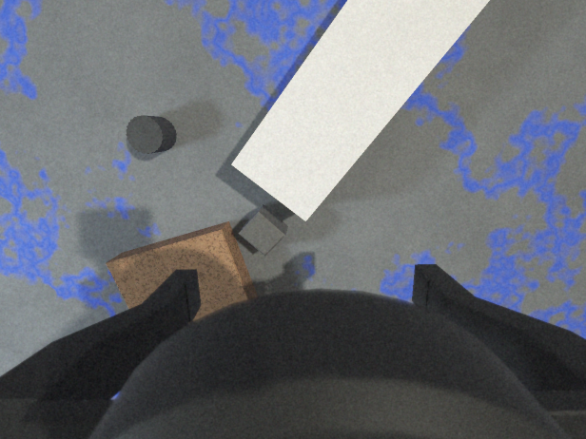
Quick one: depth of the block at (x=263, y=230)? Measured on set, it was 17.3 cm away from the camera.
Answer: 17.3 cm
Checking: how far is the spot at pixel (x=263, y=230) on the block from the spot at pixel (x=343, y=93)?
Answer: 8.1 cm
